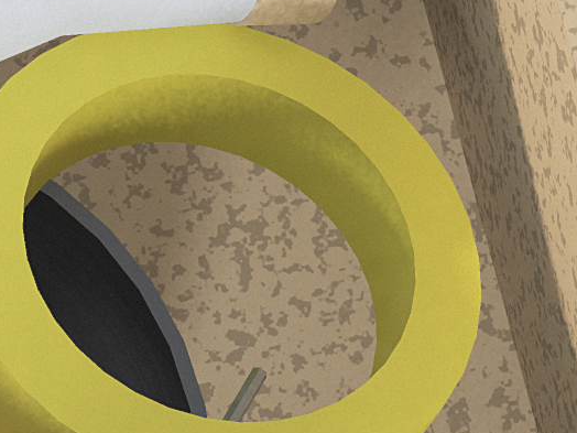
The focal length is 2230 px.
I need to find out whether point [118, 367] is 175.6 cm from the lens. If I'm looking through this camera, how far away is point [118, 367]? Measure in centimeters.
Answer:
45.7 cm
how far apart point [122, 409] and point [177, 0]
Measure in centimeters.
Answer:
8.1 cm
